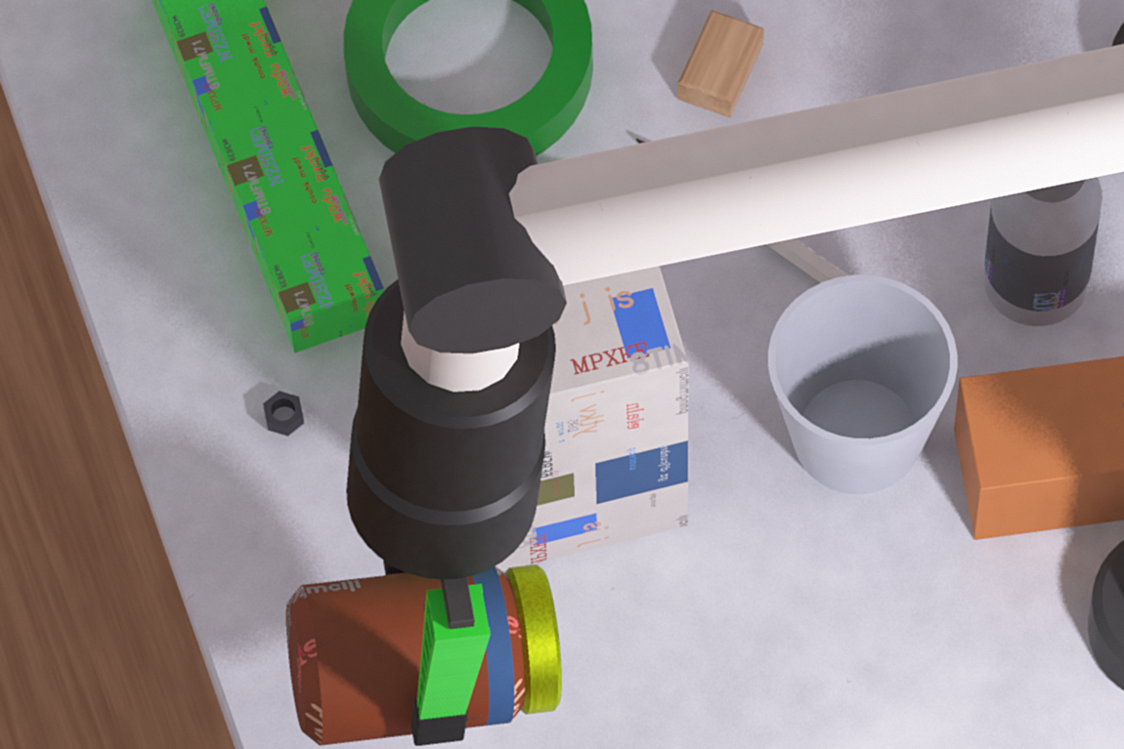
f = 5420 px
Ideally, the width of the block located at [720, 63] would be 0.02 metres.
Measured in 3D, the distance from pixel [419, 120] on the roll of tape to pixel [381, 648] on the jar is 0.34 metres.
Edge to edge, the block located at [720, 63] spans 0.03 metres.
